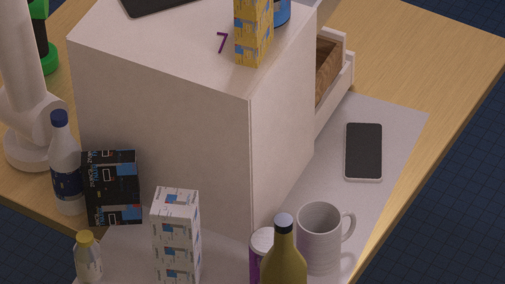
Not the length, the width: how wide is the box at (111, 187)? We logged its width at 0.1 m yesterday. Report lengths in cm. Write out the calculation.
Real span: about 10.0 cm, as given
So the width is 10.0 cm.
